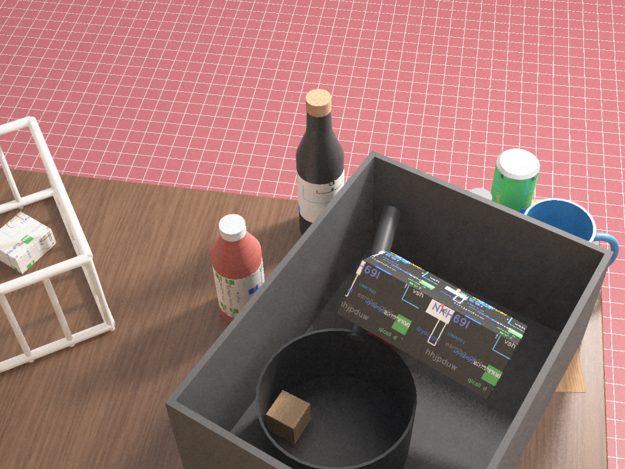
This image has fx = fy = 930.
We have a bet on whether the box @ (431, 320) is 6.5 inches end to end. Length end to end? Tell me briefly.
The true length of the box @ (431, 320), not its pixel size, is 6.9 inches.

